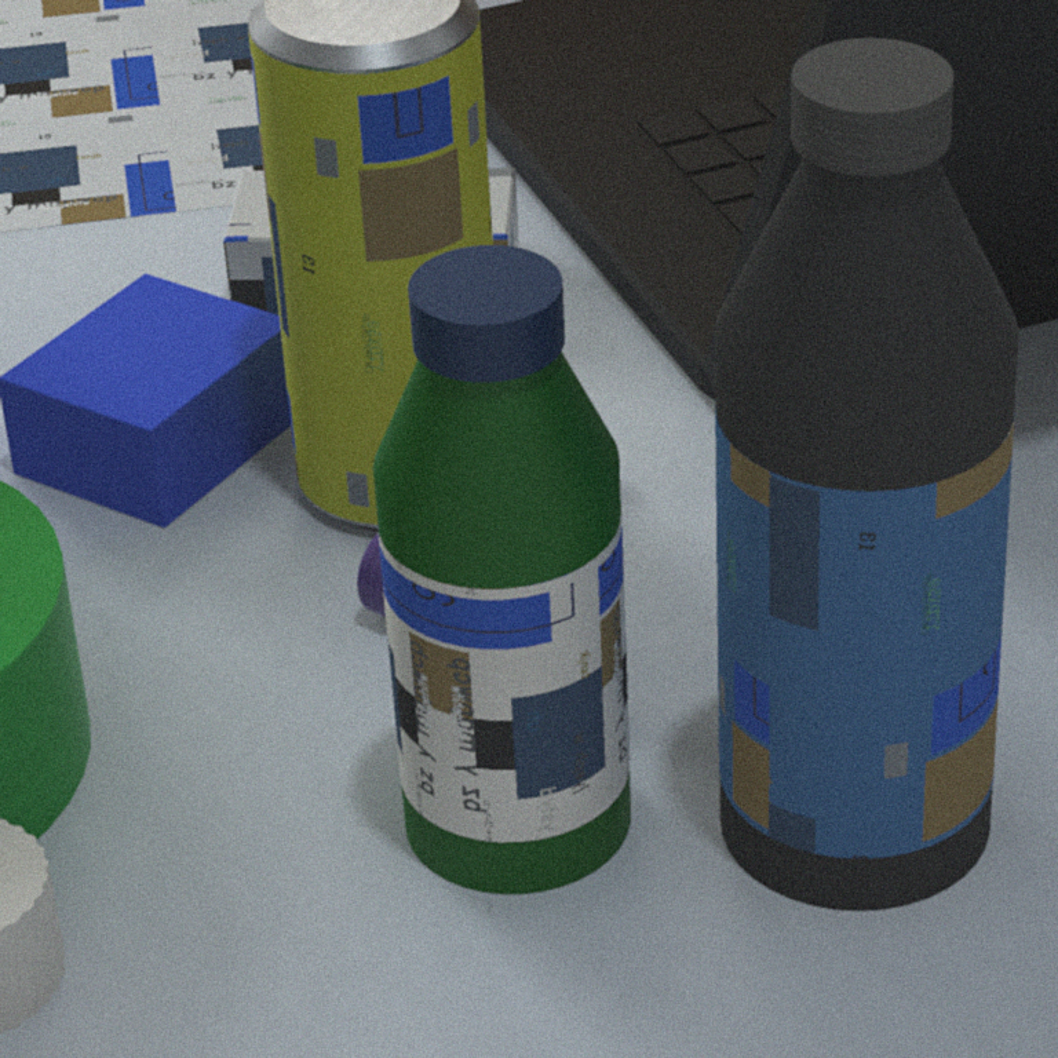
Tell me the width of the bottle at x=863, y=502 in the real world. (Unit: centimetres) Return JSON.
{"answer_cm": 5.8}
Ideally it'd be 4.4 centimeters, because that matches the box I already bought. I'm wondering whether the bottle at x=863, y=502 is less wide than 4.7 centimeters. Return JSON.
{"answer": false}
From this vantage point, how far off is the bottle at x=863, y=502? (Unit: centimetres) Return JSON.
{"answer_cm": 58.4}
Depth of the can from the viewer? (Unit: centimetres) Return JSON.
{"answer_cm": 70.1}
